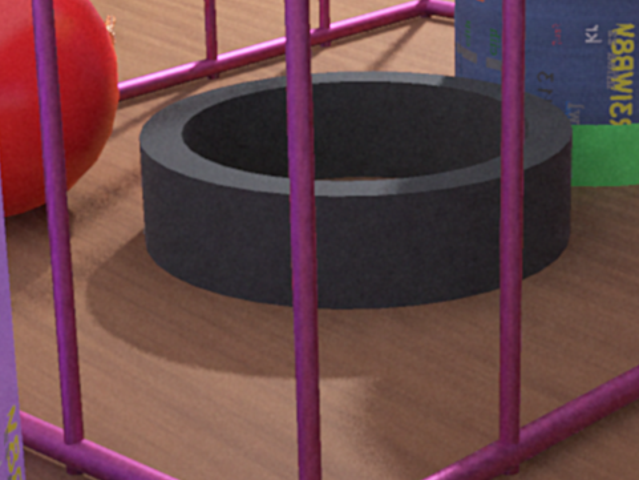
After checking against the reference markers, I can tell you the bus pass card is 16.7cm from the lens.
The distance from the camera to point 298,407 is 28.1cm.
